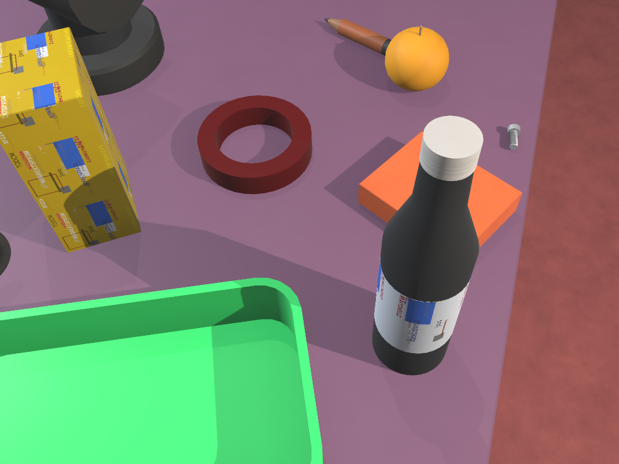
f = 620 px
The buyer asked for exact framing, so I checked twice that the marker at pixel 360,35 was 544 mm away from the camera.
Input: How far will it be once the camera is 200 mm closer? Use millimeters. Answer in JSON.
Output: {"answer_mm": 344}
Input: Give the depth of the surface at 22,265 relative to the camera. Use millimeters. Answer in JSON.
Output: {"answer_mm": 428}
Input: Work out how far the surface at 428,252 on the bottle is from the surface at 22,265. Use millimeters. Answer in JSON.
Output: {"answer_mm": 292}
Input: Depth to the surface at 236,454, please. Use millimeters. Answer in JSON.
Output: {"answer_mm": 346}
